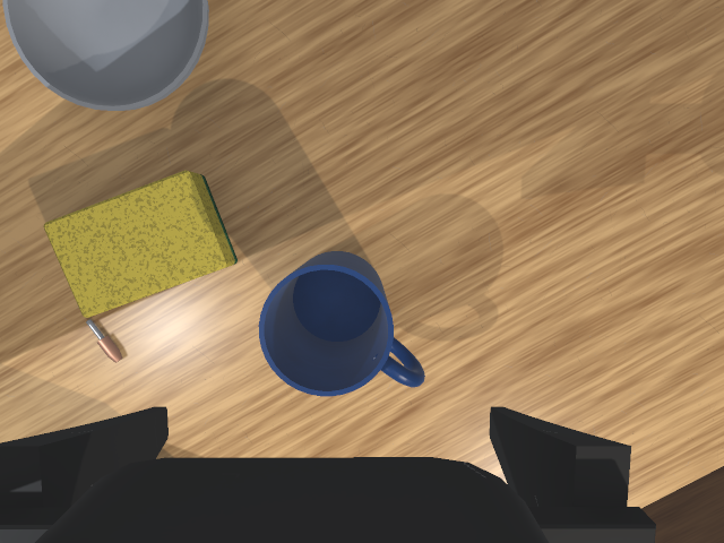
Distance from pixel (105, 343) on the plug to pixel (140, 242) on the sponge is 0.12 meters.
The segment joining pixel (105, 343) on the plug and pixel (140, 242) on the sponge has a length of 0.12 meters.
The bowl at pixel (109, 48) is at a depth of 0.416 meters.
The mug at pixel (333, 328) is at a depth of 0.446 meters.
